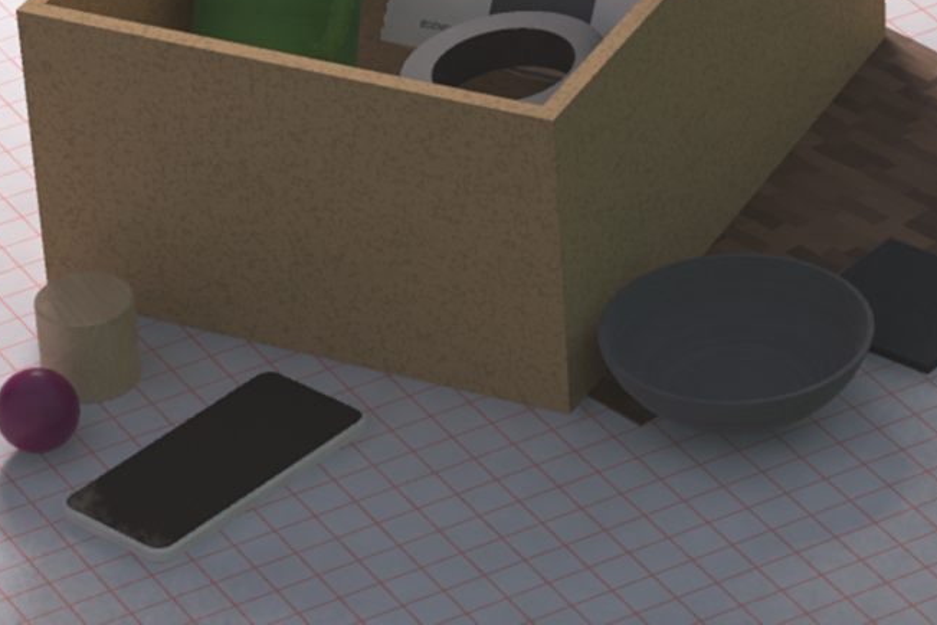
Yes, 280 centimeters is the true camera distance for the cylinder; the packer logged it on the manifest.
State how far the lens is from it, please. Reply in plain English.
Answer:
That's given as 280 centimeters.
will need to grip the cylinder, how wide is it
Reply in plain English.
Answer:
5 centimeters
